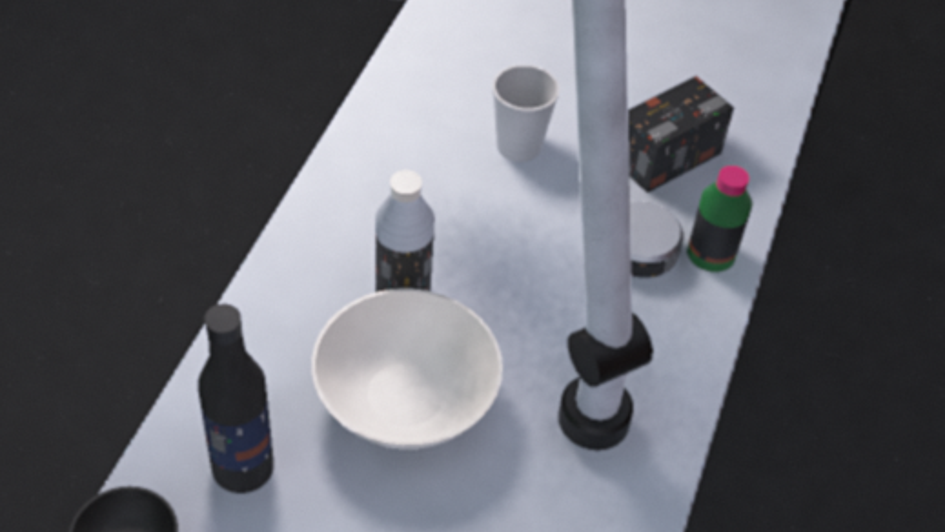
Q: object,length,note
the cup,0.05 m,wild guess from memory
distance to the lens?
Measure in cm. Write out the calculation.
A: Physical span ≈ 10.8 cm
Opposite edges: (525, 64), (525, 161)
Apparent span = 161 - 64 = 97 px
Focal length ≈ 1360 px
Depth = focal length * physical span / apparent span = 1360 * 10.8 / 97 = 151.4 cm
